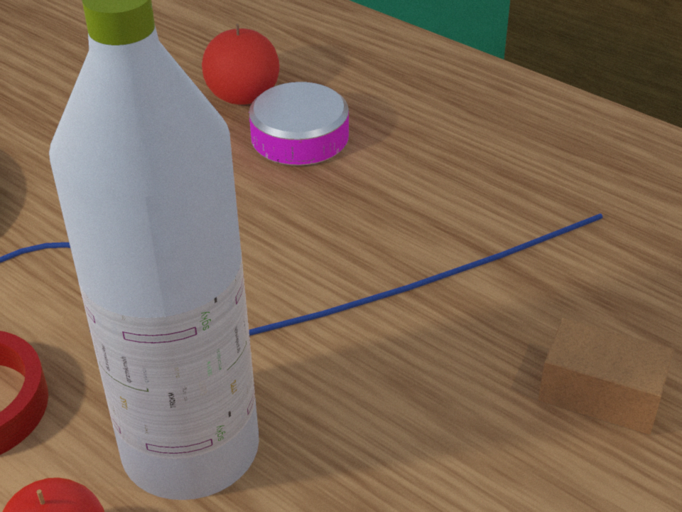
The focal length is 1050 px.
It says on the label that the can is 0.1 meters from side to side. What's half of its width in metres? 0.05
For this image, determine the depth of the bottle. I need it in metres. 0.62
